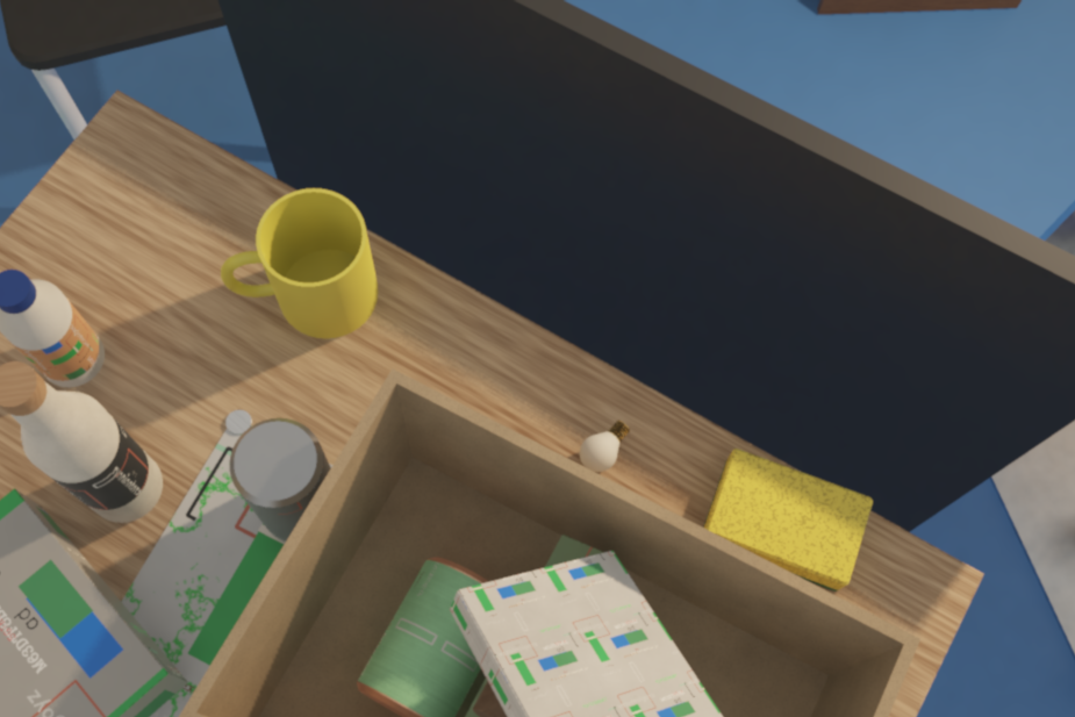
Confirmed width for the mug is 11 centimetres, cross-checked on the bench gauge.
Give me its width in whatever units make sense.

11 centimetres

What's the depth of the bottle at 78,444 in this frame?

About 76 centimetres

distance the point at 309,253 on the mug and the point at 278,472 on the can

About 25.8 centimetres

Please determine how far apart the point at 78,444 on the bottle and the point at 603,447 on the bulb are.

About 38.6 centimetres

